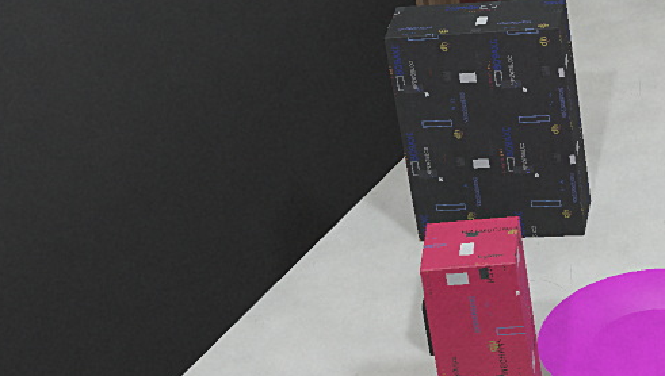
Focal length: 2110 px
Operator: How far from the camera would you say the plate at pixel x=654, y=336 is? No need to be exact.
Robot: 1.8 m
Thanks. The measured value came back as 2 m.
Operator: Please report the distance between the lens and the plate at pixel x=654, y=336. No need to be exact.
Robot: 2 m
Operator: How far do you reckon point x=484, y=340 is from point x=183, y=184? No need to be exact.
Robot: 0.8 m
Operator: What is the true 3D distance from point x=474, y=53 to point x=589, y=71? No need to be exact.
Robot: 0.4 m
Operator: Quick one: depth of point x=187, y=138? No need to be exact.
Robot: 2.5 m
